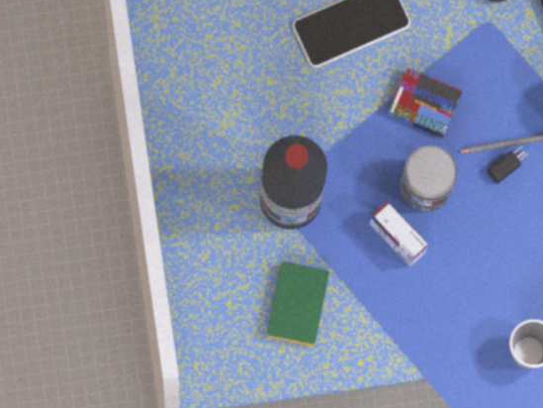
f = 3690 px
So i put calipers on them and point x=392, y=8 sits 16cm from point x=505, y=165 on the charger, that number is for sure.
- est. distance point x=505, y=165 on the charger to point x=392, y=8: 16cm
